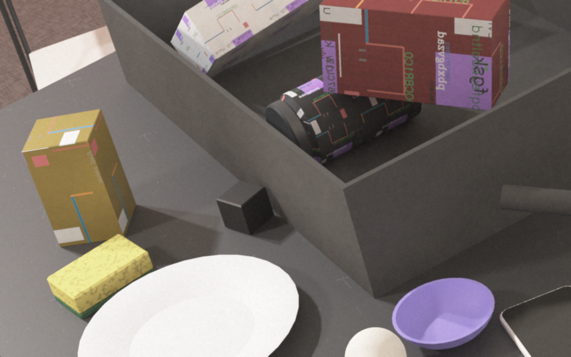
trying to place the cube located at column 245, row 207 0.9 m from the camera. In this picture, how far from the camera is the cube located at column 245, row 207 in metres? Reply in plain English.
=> Measured from the camera, the cube located at column 245, row 207 is 1.59 m away.
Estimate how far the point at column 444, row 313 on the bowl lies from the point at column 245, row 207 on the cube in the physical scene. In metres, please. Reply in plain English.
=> From the point at column 245, row 207 on the cube to the point at column 444, row 313 on the bowl it is 0.26 m.
